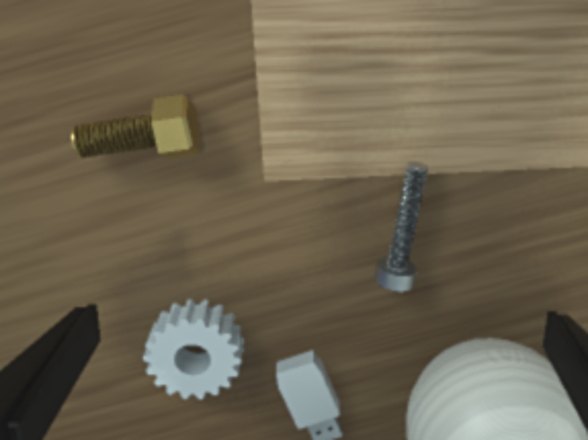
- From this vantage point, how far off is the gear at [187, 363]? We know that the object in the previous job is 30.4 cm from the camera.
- About 26 cm
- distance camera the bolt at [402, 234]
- About 23.2 cm
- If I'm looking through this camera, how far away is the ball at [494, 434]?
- About 21.1 cm
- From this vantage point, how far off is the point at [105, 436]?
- About 28.5 cm
